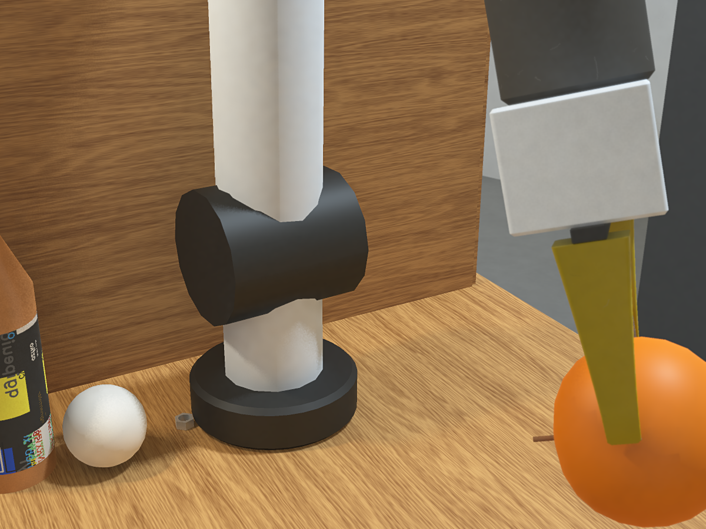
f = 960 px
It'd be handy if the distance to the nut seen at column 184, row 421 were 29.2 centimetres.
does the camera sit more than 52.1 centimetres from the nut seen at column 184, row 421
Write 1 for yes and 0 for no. 1
